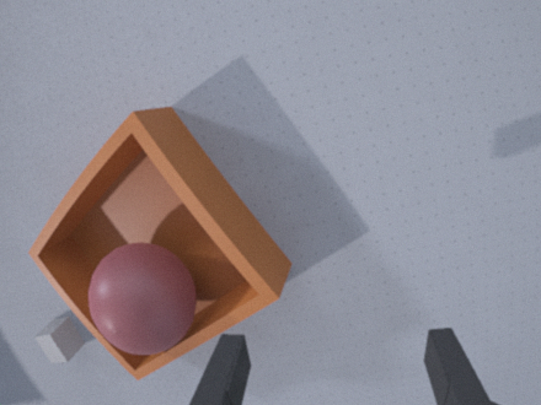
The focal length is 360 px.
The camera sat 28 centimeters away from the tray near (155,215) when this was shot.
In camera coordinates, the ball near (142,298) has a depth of 22 centimeters.
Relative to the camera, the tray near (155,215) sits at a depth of 28 centimeters.
